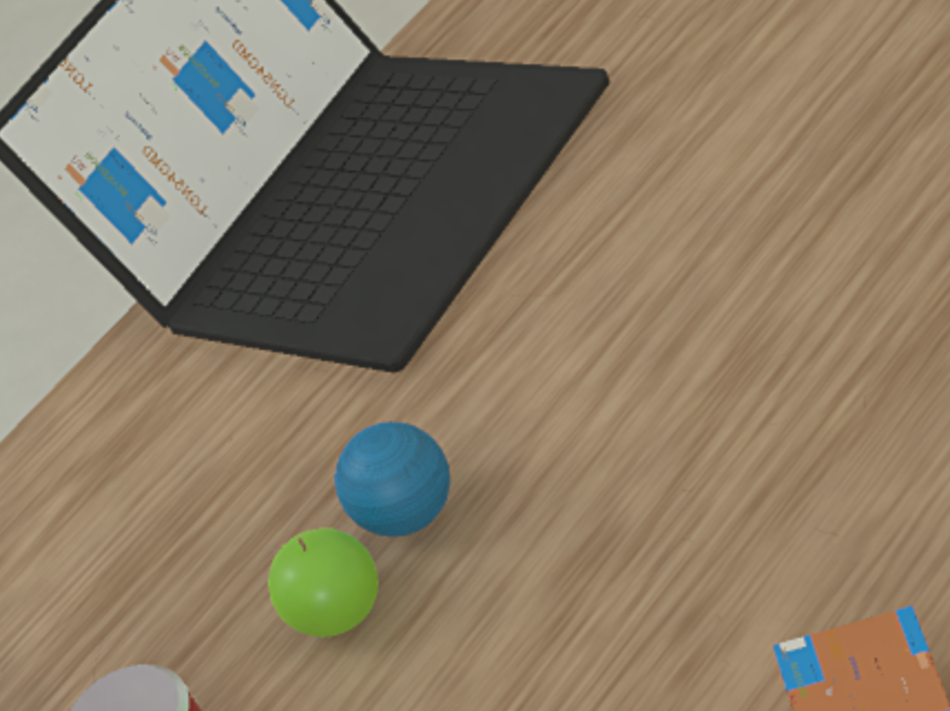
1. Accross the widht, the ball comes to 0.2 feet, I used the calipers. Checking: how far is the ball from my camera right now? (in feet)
3.7 feet.
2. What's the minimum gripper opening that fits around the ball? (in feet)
0.2 feet.
